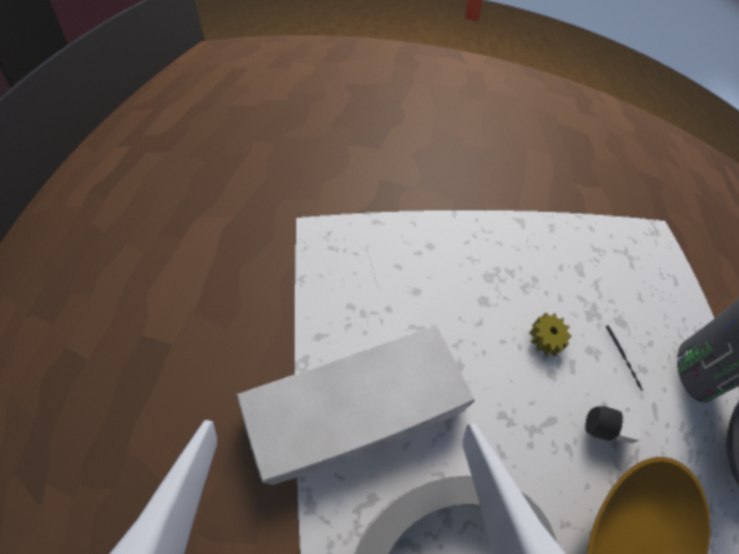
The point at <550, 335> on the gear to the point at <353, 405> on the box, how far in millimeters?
132
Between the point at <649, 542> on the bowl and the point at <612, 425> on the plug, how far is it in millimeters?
87
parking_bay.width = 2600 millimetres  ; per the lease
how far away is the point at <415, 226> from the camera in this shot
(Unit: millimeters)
275
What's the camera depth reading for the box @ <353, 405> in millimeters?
174
